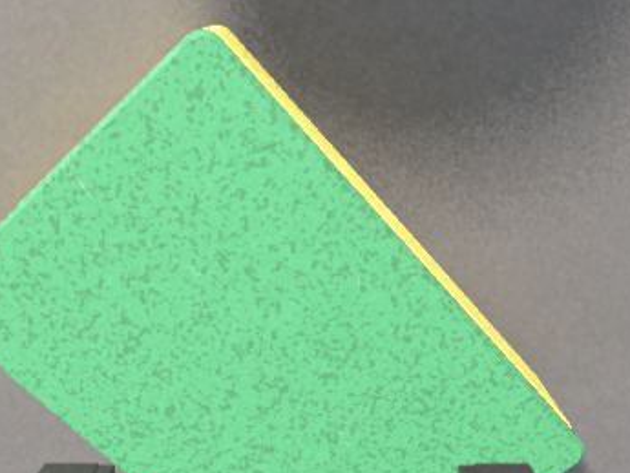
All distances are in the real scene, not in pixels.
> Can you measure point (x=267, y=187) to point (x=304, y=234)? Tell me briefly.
1 cm
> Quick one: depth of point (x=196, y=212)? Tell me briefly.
It's about 13 cm away.
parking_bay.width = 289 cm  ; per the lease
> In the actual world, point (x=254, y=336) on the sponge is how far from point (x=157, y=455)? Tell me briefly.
Roughly 3 cm.
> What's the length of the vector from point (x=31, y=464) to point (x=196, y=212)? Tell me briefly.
Around 9 cm, point to point.
